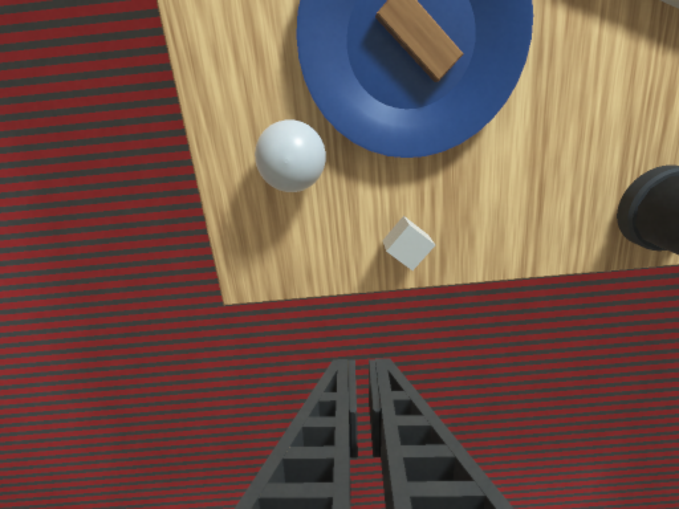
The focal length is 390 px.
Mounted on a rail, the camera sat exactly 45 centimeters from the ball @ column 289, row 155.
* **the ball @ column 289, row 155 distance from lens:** 45 centimeters
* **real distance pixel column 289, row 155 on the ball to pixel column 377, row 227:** 18 centimeters
